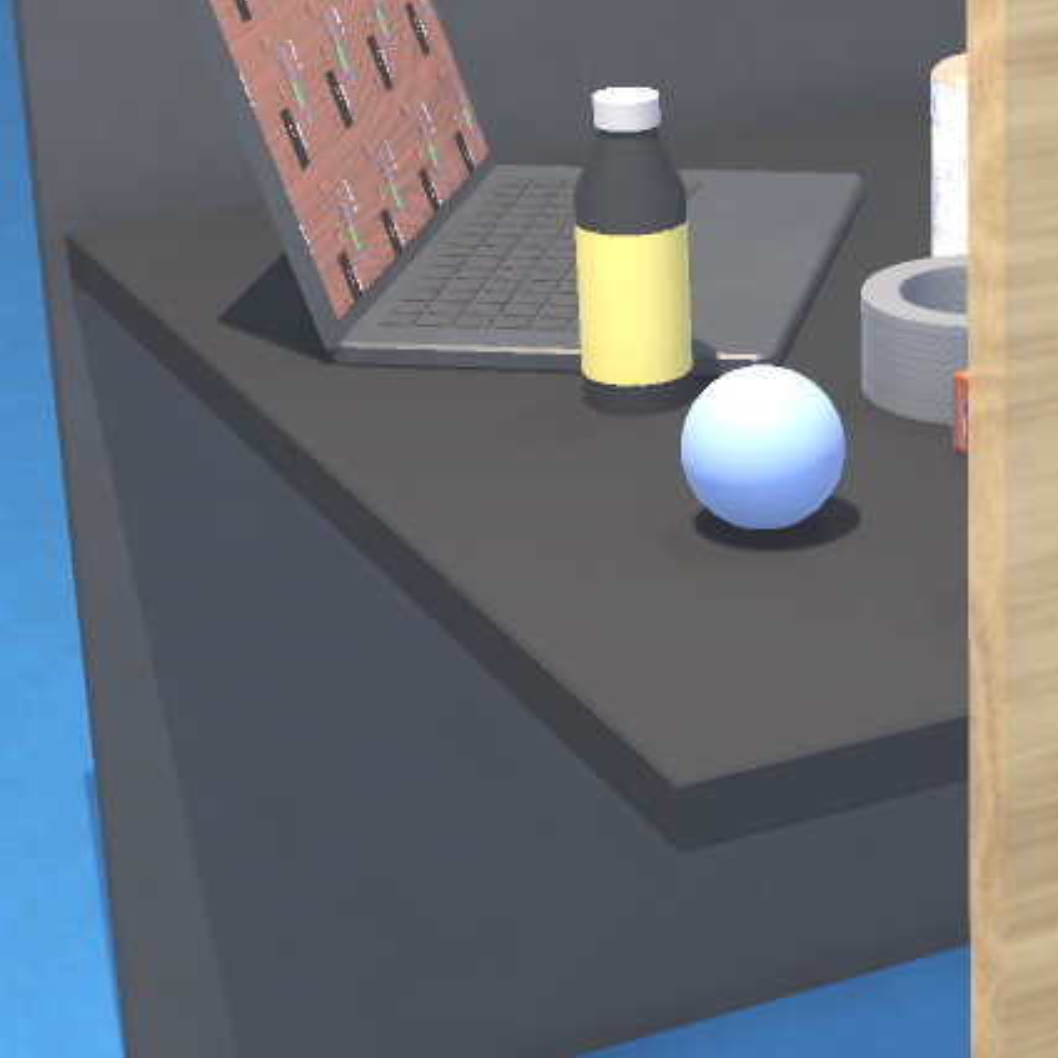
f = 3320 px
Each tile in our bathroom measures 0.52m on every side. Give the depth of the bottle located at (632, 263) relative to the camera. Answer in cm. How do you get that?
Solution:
Actual size ≈ 5.1 cm
Opposite edges: (576, 254), (688, 249)
Apparent size = √((688 - 576)² + (254 - 249)²) = 112 px
Distance from the camera = focal length × actual size / apparent size = 3320 × 5.1 / 112 = 151.2 cm
